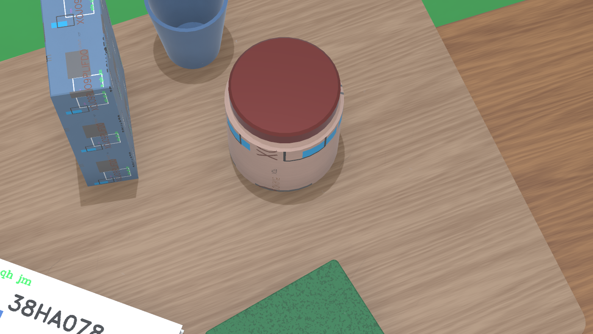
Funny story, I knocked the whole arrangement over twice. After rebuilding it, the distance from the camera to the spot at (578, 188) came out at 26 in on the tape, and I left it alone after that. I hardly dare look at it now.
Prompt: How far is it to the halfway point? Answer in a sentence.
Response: That would be 13 in.

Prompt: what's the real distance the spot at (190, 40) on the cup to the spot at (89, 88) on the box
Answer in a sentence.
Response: I get 4.5 in.

